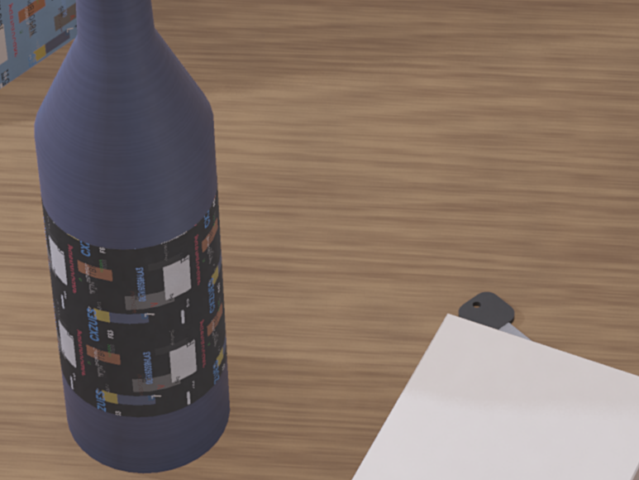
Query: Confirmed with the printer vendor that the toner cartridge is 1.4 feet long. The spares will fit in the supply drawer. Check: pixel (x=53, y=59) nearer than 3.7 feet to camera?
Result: No
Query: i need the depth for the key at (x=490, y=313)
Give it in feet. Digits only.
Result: 4.9
